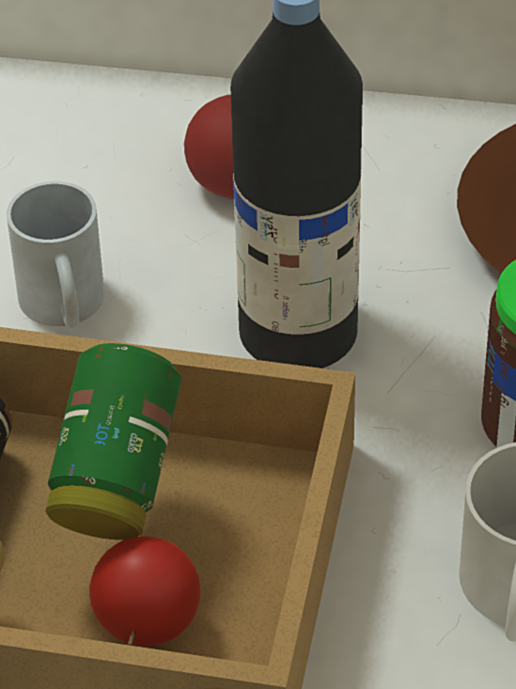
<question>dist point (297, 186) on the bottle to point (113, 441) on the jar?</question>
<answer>0.22 m</answer>
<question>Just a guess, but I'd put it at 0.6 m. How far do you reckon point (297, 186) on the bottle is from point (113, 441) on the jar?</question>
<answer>0.22 m</answer>
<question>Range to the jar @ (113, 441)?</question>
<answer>1.39 m</answer>
